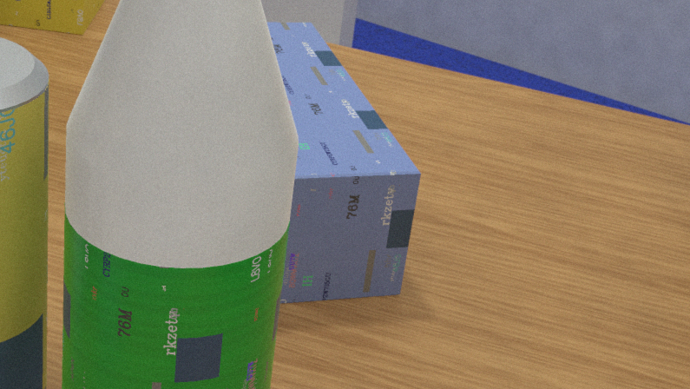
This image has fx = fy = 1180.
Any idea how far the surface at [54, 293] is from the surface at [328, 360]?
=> 11.4 centimetres
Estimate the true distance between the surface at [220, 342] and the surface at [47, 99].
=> 9.2 centimetres
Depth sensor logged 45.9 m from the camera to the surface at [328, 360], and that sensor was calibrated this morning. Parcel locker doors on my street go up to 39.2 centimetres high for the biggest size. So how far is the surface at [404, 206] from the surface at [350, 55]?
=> 26.8 centimetres
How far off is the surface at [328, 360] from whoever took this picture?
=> Roughly 45.9 centimetres. The 45.9 m figure must have the wrong number or unit.
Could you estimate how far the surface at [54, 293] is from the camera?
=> 47.5 centimetres
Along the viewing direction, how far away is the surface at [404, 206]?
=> 48.1 centimetres
